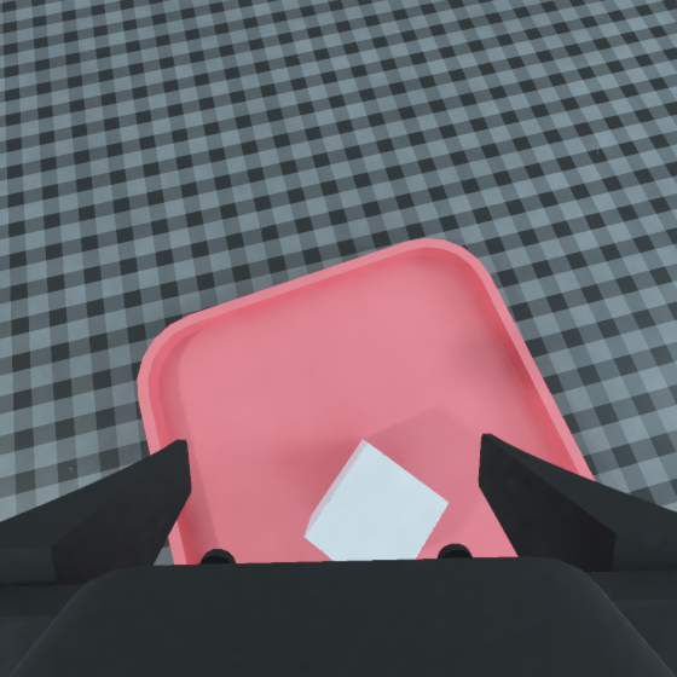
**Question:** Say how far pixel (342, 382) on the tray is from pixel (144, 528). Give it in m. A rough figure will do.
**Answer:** 0.14

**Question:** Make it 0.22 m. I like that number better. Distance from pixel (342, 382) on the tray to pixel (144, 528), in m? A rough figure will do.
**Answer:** 0.14

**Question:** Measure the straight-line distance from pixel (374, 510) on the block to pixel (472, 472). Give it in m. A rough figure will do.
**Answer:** 0.07

